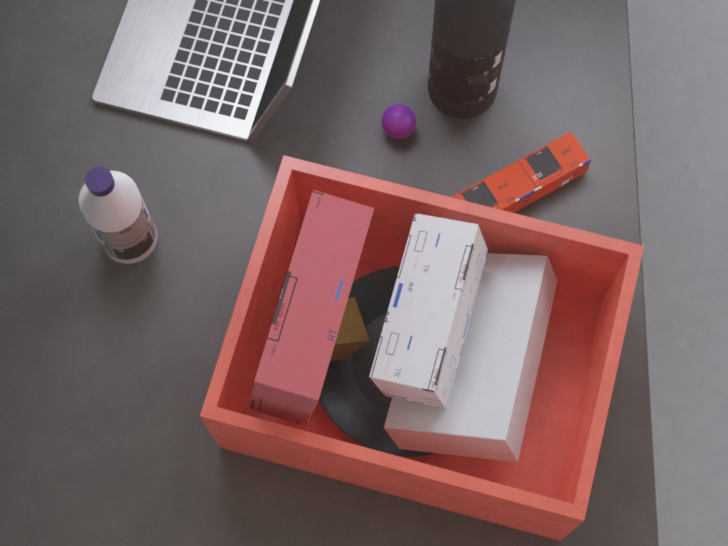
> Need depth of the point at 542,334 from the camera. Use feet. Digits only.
4.6
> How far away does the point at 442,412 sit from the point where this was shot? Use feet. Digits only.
4.4
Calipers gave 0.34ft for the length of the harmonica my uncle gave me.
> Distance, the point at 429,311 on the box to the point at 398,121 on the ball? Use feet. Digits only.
1.1
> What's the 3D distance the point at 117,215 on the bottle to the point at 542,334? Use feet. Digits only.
1.6
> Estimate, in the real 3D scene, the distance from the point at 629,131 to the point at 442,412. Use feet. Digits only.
1.6
